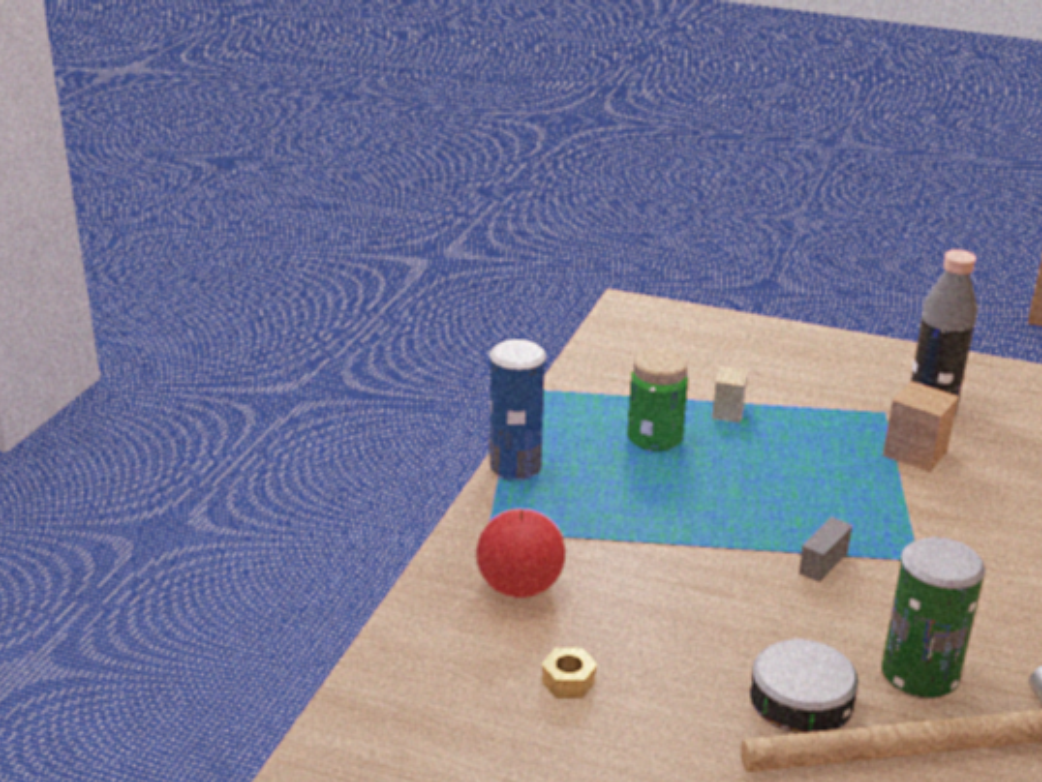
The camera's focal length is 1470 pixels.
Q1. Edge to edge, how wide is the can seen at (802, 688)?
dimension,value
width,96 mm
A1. 96 mm

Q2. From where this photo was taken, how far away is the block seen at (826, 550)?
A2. 1516 mm

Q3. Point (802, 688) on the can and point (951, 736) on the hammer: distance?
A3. 137 mm

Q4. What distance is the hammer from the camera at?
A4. 1305 mm

